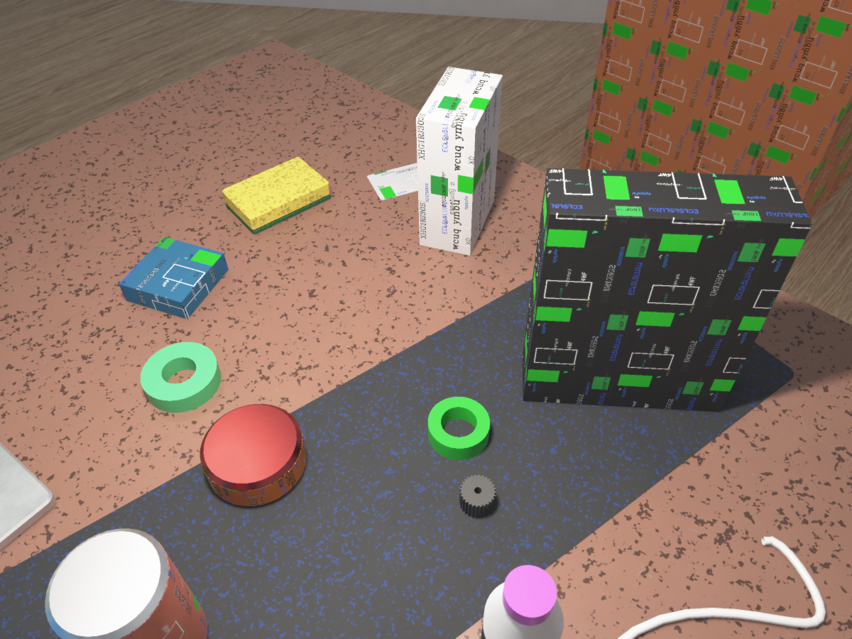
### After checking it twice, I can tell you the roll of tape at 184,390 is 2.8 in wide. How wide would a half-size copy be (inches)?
1.4

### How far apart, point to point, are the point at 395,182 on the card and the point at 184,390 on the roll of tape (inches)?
15.6

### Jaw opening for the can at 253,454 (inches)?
3.4

